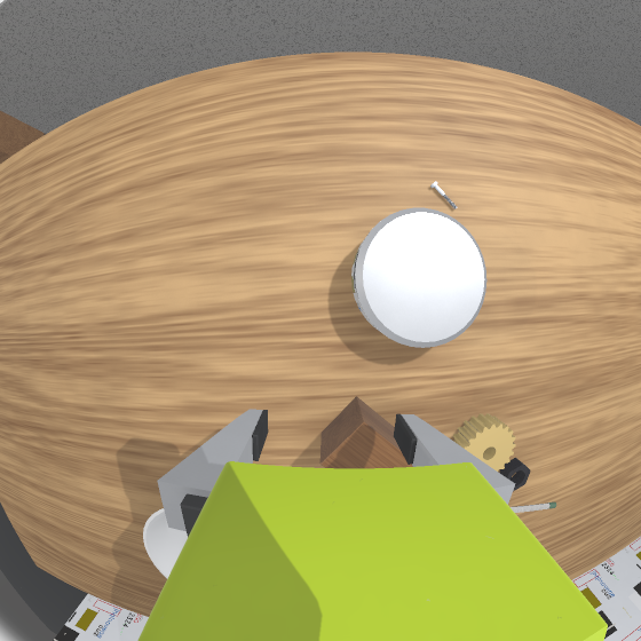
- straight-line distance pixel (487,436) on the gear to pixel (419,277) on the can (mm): 129
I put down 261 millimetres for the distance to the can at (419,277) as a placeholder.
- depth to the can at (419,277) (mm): 171
